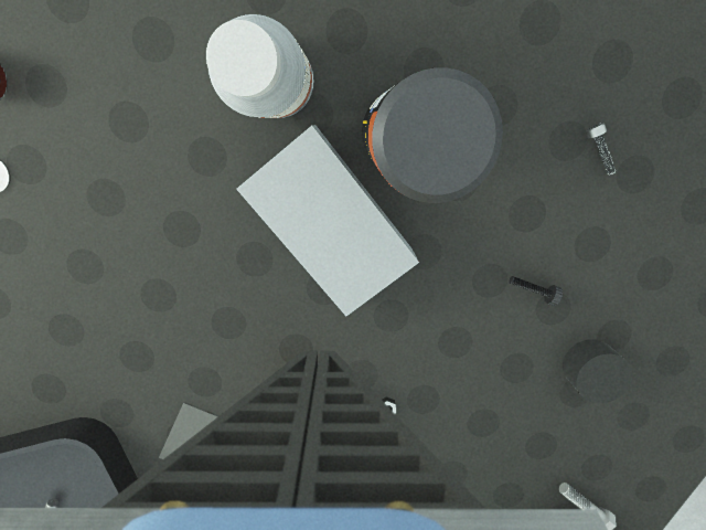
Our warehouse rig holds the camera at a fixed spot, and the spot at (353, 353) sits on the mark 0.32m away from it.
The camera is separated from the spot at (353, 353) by 0.32m.
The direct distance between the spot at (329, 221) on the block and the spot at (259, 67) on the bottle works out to 0.1m.
